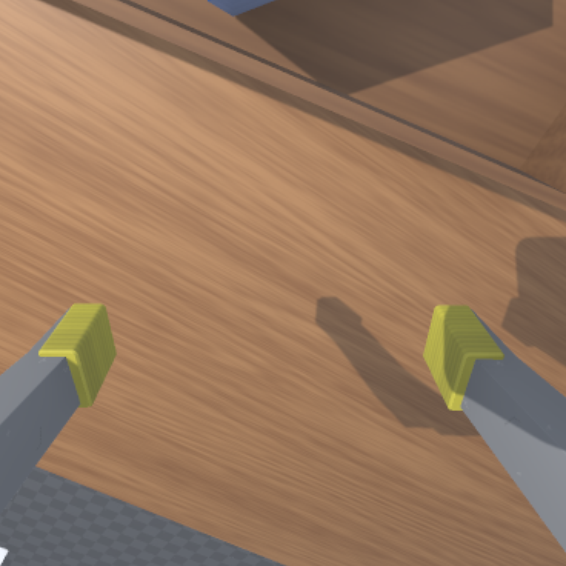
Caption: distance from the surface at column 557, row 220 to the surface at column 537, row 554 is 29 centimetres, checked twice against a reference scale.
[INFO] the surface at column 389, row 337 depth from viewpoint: 23 centimetres
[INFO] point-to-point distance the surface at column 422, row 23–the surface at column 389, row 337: 15 centimetres
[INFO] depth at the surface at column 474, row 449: 28 centimetres
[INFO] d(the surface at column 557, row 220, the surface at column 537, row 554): 29 centimetres
